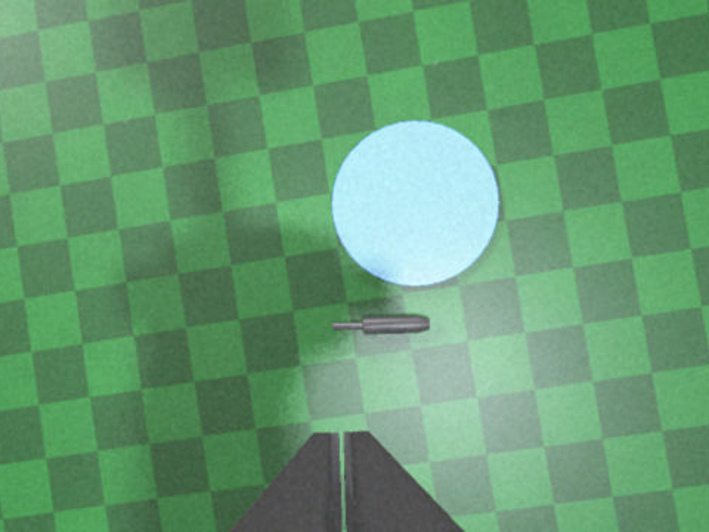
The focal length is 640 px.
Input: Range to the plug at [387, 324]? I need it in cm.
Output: 36.5 cm
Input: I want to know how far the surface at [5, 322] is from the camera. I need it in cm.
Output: 38.5 cm
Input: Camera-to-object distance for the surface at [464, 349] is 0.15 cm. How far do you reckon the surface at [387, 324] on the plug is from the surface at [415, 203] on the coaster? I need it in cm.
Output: 7.1 cm
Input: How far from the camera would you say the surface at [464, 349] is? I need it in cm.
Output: 0.15 cm can't be right. It looks like about 37.3 cm.
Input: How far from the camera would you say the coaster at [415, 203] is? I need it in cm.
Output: 37.2 cm
